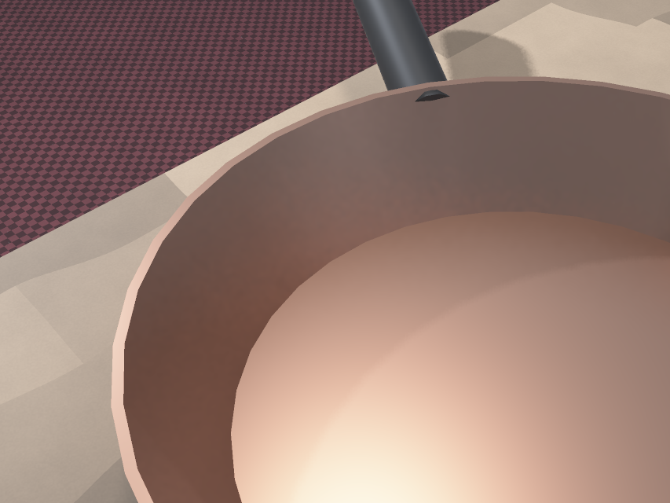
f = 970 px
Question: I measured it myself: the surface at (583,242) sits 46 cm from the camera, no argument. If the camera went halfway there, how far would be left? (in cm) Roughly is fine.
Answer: That would be 23 cm.

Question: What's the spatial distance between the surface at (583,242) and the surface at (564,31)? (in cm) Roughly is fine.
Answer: I get 21 cm.

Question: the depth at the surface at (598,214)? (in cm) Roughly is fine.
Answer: 47 cm.

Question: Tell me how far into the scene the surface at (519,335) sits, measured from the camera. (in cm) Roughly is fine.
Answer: 42 cm.

